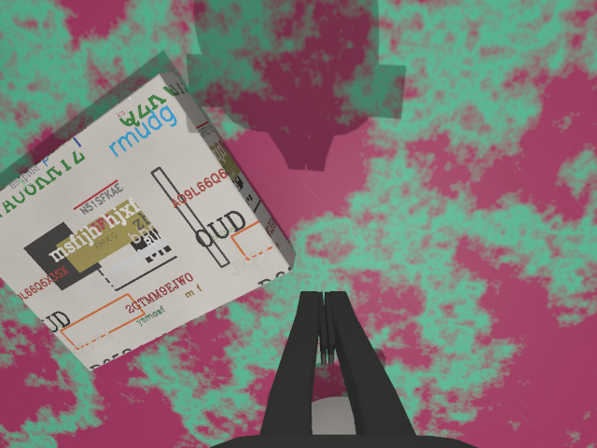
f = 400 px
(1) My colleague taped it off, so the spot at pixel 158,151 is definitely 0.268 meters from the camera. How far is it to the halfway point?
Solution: Going by the figure you gave, it's 0.134 meters.
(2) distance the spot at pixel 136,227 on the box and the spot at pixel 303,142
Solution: It comes to 0.136 meters.
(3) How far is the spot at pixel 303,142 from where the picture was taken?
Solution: Depth: 0.285 meters.
